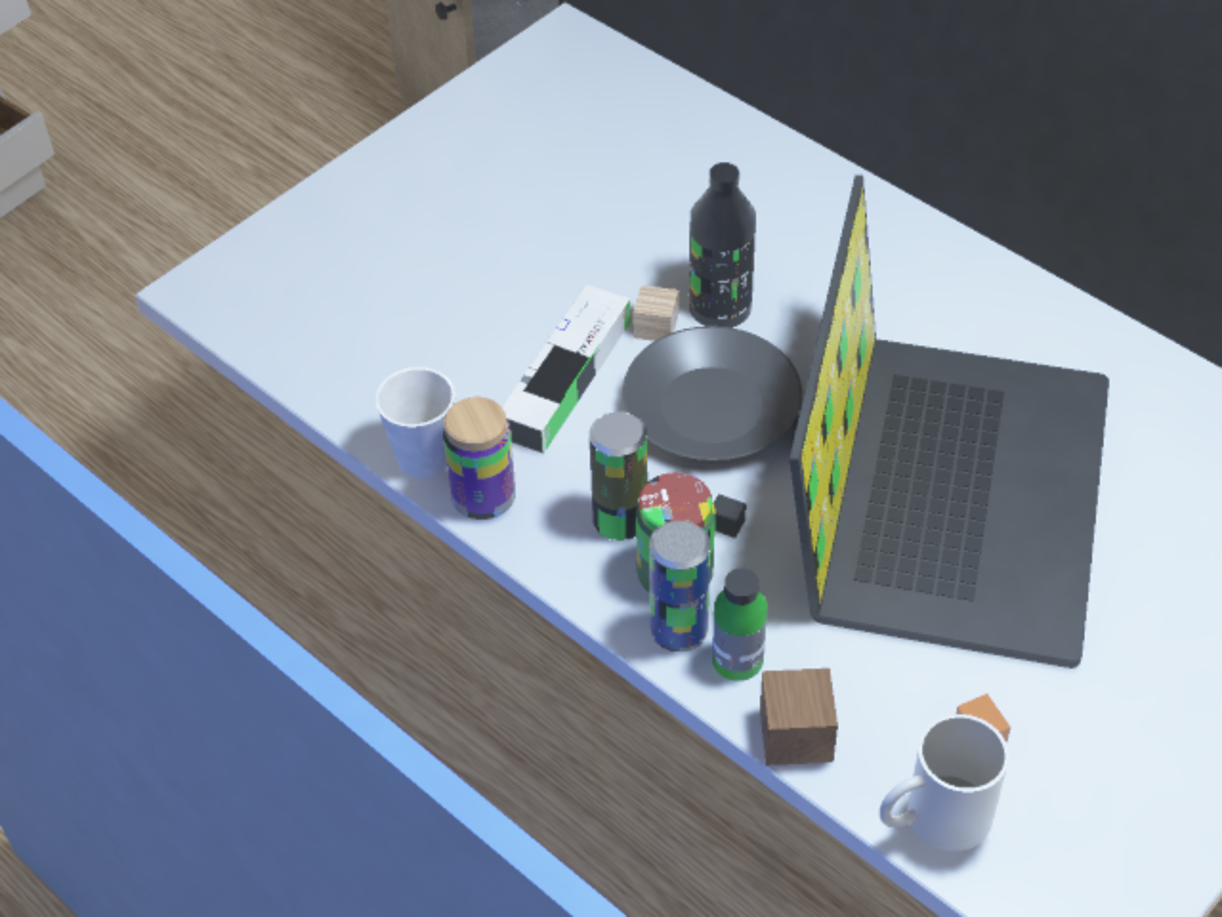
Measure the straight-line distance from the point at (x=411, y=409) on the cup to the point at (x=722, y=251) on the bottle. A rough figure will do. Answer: 35 cm
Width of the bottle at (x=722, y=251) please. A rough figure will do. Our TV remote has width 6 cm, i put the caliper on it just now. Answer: 6 cm
